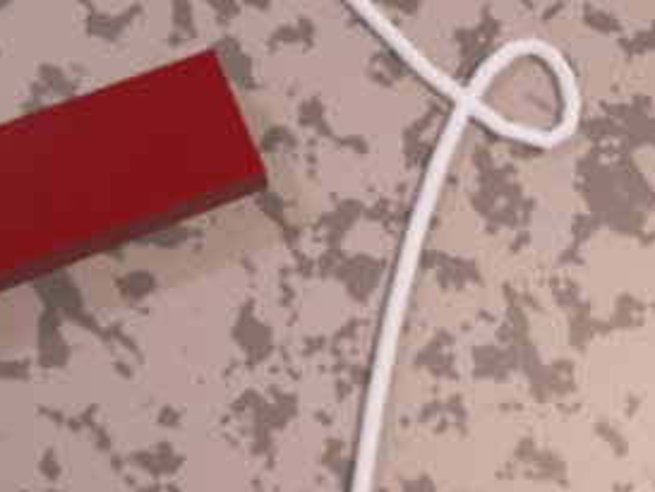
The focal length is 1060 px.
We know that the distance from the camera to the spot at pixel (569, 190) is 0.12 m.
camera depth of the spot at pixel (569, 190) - 0.12 m
